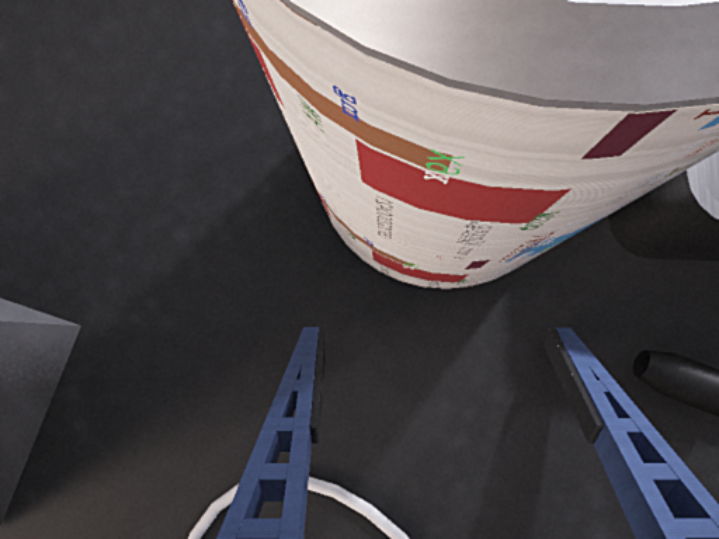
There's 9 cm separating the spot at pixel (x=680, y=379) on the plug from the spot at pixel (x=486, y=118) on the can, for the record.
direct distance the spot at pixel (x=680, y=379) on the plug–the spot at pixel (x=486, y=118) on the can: 9 cm
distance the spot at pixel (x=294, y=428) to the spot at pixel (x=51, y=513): 7 cm
